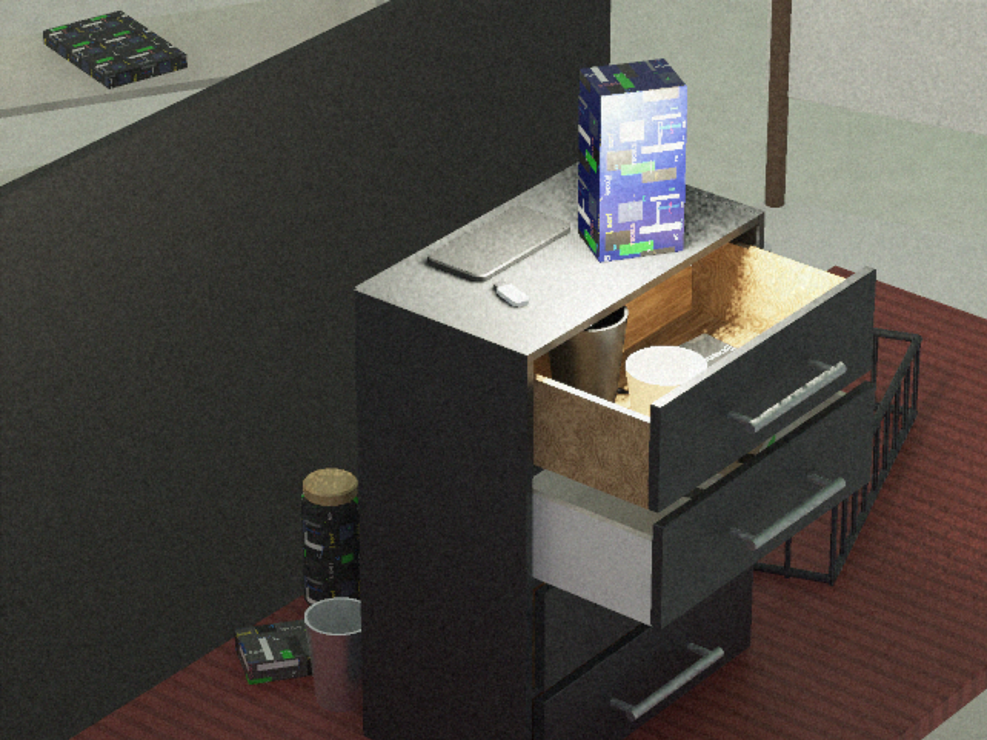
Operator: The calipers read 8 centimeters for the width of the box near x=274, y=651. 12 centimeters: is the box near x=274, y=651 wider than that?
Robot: No
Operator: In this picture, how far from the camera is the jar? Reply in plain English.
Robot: That's 463 centimeters.
